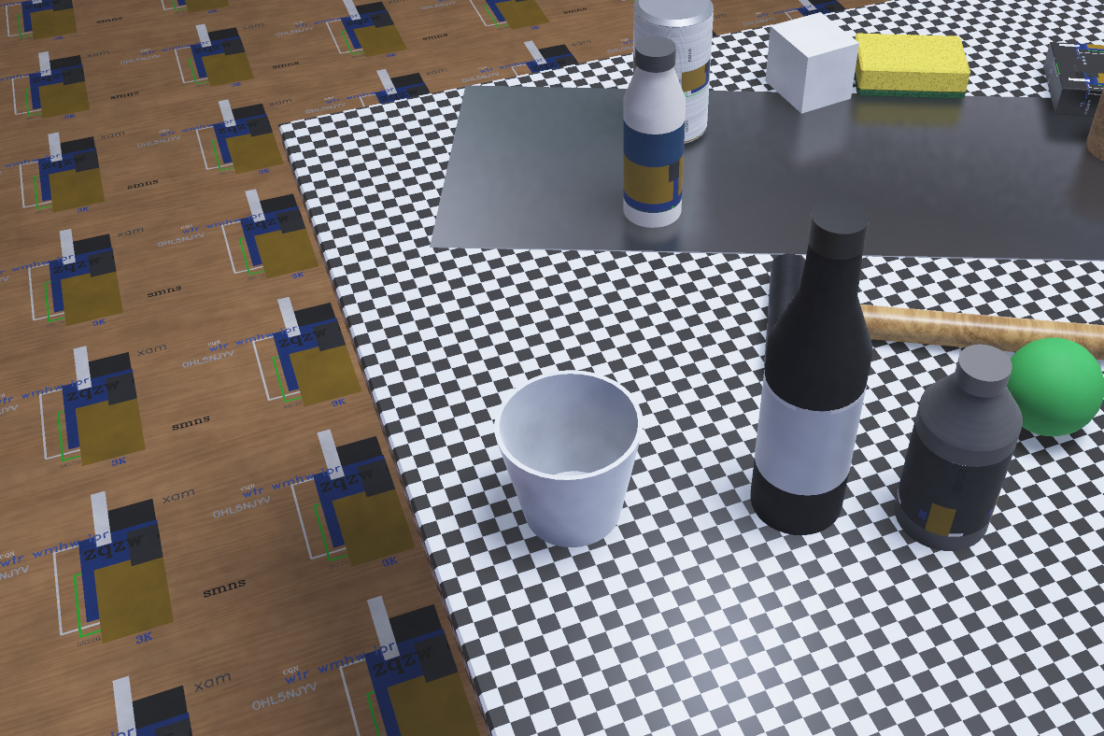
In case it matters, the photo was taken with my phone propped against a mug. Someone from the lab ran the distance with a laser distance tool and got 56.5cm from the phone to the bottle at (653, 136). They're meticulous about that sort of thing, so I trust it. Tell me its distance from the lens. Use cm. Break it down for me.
Depth = 56.5 cm (your figure)
There's nothing to calculate: the depth is 56.5 cm.
